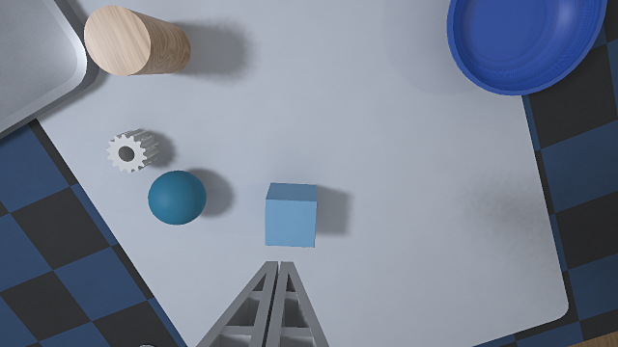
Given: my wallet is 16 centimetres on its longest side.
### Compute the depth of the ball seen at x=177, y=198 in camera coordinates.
About 23 centimetres.

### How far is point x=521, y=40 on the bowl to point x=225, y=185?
About 24 centimetres.

